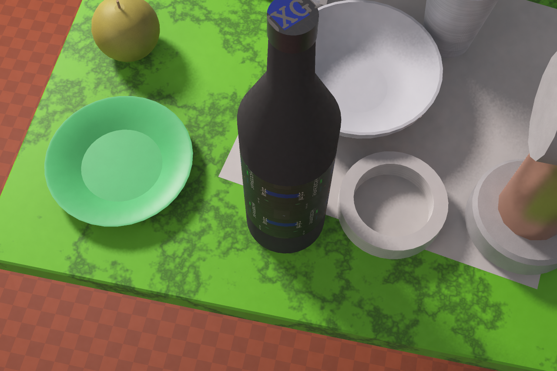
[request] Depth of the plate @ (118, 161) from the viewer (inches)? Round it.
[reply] 27
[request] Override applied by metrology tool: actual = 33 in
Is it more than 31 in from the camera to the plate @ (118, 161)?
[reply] Yes
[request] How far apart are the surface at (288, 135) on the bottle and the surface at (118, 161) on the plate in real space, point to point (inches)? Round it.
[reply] 13
